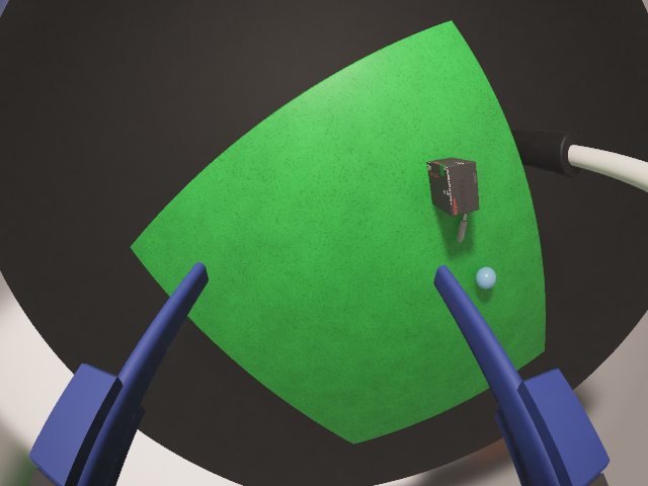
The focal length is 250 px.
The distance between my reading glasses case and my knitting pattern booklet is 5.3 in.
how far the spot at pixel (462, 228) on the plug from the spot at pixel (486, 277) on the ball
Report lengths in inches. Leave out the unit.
4.1
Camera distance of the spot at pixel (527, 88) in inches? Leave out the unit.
33.4
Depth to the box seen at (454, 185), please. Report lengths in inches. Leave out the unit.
11.2
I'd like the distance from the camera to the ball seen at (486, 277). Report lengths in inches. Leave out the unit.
14.7
